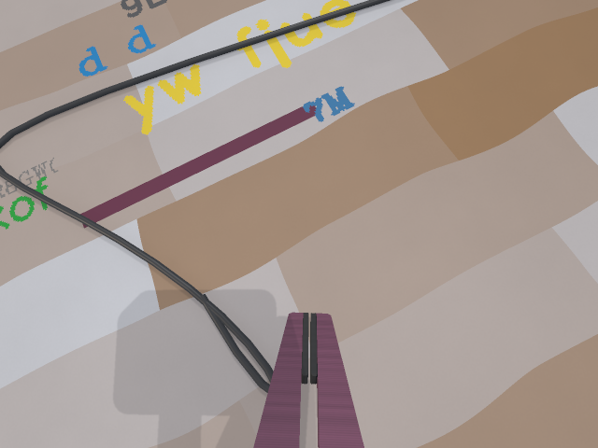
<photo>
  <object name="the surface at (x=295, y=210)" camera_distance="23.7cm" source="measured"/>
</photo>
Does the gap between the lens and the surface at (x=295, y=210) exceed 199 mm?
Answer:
Yes
